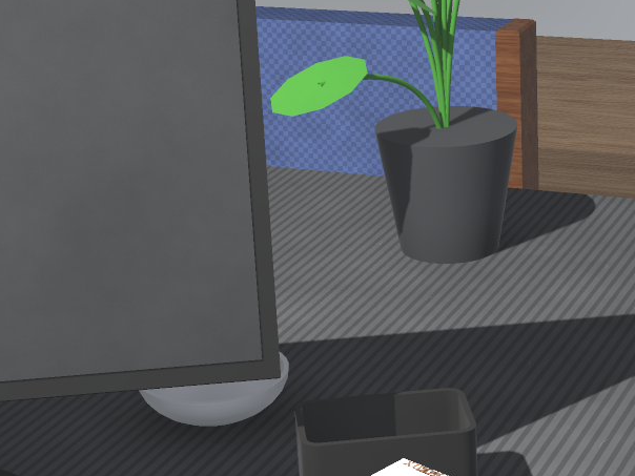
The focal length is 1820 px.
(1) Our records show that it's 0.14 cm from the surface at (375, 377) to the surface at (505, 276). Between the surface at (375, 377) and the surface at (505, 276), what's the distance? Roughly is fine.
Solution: Roughly 19 cm. The 0.14 cm figure must have the wrong number or unit.
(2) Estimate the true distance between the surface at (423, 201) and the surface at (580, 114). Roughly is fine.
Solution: About 370 cm.
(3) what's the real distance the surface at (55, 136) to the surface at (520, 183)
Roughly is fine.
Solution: About 163 cm.
